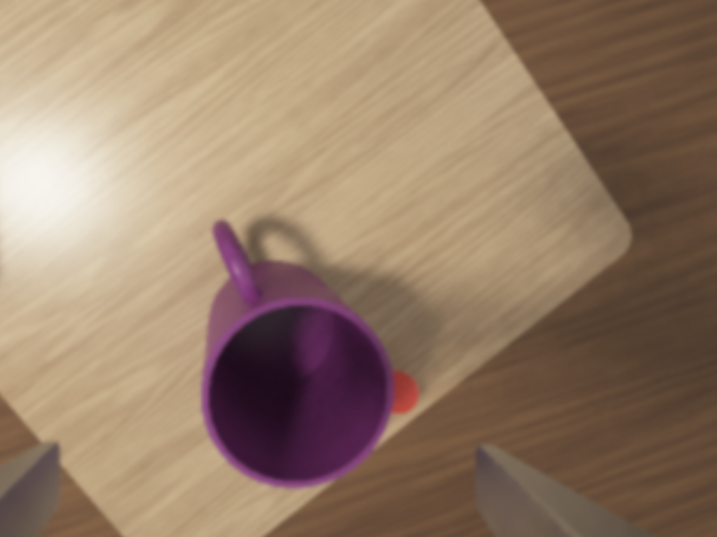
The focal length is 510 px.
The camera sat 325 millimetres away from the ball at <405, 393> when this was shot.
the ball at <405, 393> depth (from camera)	325 millimetres
